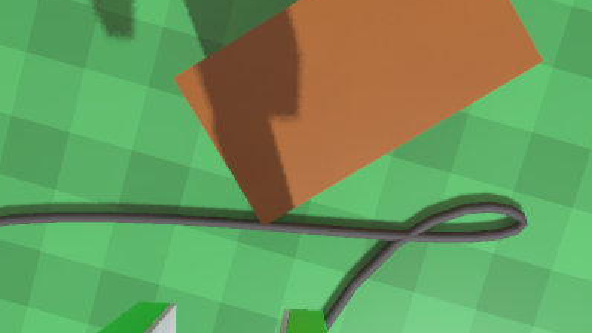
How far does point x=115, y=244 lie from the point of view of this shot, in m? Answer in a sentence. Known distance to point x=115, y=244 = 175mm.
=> The depth is 0.175 m.
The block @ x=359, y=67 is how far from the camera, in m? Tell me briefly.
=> Depth: 0.118 m.
